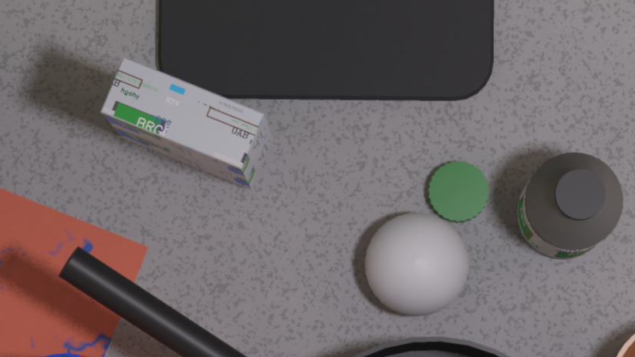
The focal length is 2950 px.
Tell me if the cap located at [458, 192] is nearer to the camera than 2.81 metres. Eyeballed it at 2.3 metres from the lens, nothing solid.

Yes.

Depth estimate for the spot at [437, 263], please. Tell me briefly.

Roughly 1.87 metres.

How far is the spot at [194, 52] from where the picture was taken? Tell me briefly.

Looks like 1.93 metres.

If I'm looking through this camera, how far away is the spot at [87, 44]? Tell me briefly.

1.95 metres or so.

